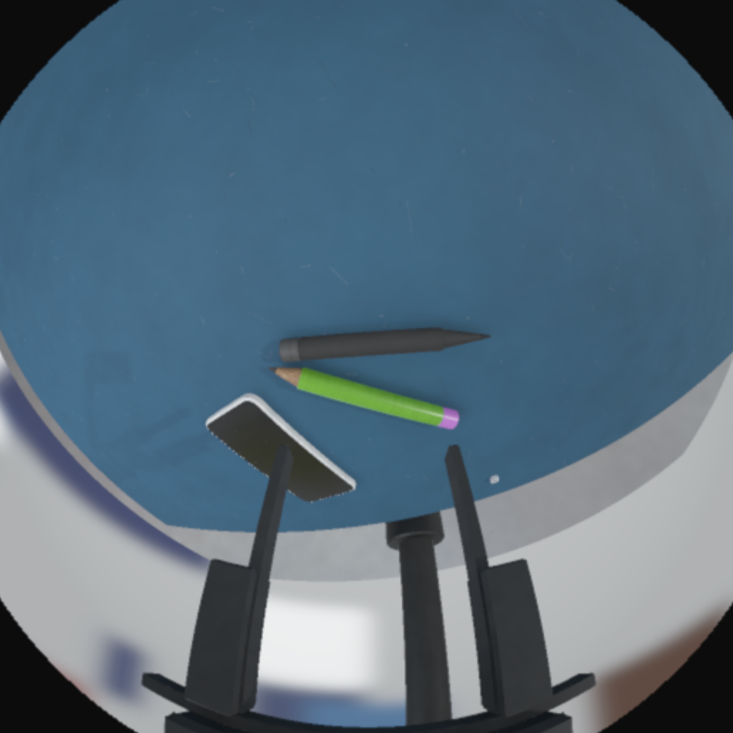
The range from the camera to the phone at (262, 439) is 22.7 cm.
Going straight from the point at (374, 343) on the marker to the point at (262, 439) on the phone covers 14.1 cm.
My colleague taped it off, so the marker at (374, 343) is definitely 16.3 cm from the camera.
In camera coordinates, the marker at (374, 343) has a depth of 16.3 cm.
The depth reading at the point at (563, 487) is 193.1 cm.
